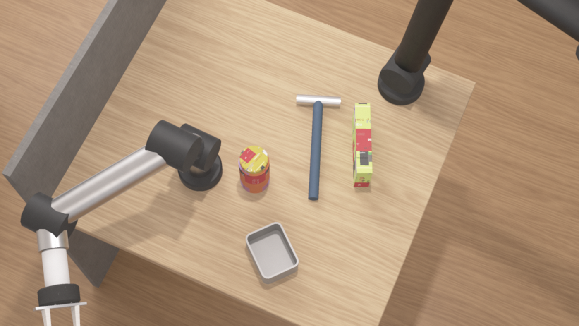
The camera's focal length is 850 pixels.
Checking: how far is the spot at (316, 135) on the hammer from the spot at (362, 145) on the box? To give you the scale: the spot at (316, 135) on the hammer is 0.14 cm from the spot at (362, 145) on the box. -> 0.14 cm can't be right. It looks like about 0.14 meters.
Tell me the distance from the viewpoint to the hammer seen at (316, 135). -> 2.08 meters.
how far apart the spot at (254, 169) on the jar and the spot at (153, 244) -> 0.31 meters.
